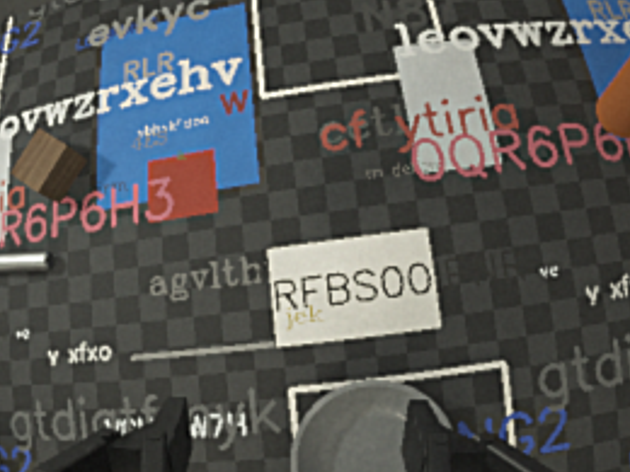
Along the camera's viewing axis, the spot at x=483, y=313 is 0.26 meters out.
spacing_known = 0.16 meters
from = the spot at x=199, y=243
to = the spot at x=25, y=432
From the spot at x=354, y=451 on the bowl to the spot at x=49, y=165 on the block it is 0.23 meters.
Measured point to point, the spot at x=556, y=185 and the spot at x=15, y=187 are 0.33 meters apart.
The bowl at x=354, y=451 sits 0.25 meters from the camera.
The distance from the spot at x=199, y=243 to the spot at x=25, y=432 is 0.16 meters.
